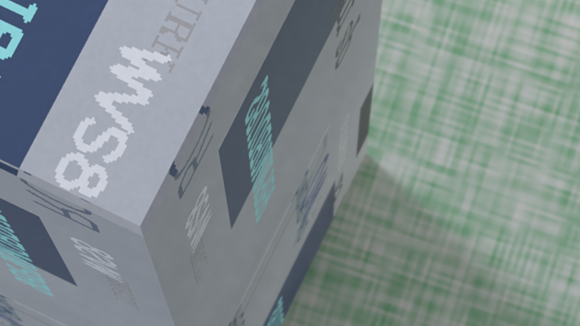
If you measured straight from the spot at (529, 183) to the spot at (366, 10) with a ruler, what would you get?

12.9 centimetres

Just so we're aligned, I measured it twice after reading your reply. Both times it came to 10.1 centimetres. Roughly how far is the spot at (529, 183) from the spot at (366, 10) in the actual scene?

10.1 centimetres

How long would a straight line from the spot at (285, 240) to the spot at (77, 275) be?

7.6 centimetres

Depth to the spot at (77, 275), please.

24.5 centimetres

